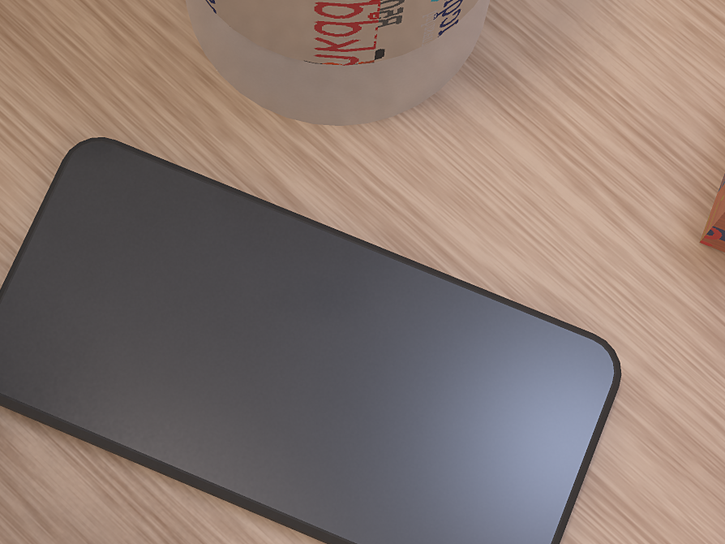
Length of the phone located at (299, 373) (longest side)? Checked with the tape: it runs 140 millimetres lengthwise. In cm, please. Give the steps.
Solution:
Physical size ≈ 14.0 cm, as given
Answer: 14.0 cm
